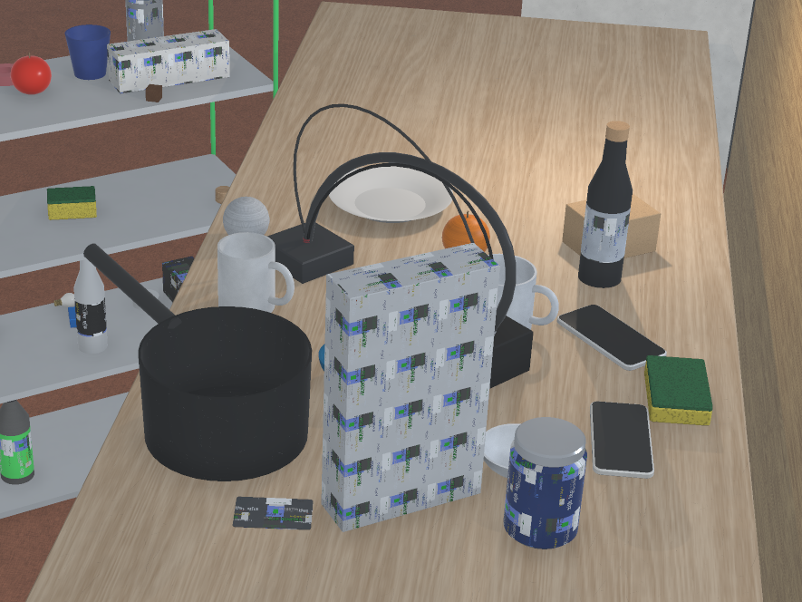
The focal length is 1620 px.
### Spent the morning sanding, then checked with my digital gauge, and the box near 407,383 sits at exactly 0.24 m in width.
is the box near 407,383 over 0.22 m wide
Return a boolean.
true

